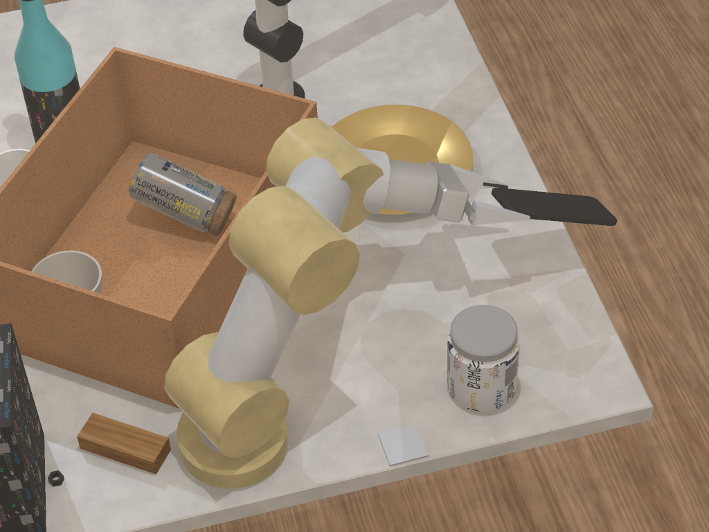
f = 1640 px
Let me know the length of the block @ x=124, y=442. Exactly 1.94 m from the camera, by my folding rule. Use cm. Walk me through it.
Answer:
Distance ~ 194.0 cm (as stated)
Endpoints: (81, 429), (165, 457)
Size in pixels = sqrt((165 - 81)**2 + (457 - 429)**2) = 89 px
Physical size = distance * size in pixels / focal length = 194.0 * 89 / 1640 = 10.5 cm
